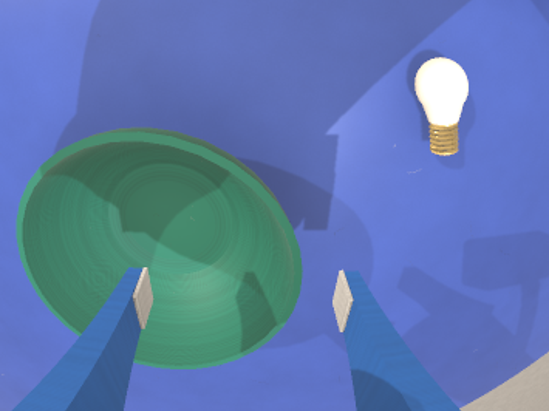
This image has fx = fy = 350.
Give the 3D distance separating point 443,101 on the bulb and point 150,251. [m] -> Around 0.151 meters.
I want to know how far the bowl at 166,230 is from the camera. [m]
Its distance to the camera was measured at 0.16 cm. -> It looks closer to 0.161 meters, so I'd double-check that 0.16 cm.
